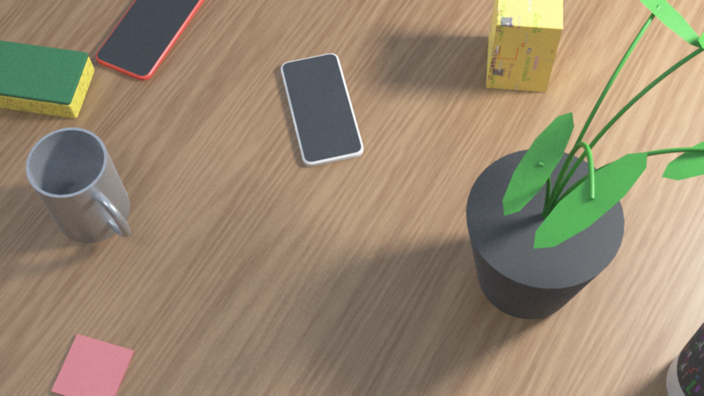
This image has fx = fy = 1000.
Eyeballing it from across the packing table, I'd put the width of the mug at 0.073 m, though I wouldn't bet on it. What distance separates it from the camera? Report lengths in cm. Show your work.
Real span ~ 7.8 cm
Edges: (45, 205), (116, 171)
Span in pixels = sqrt((116 - 45)**2 + (205 - 171)**2) = 79 px
Depth = focal length * real span / span in pixels = 1000 * 7.8 / 79 = 98.7 cm
